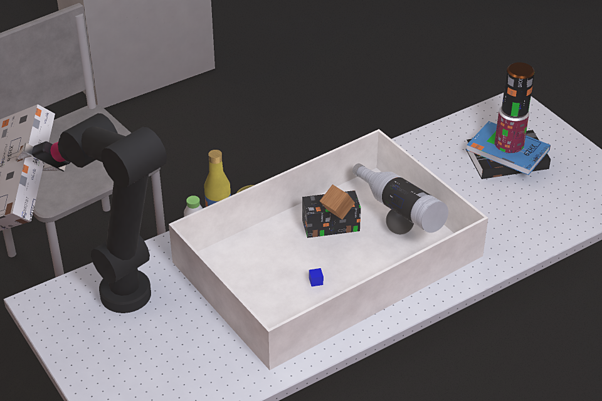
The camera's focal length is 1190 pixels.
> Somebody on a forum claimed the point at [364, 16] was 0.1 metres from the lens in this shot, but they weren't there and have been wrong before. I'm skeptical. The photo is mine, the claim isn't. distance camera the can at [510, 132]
2.94 metres.
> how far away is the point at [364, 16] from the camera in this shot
5.26 metres.
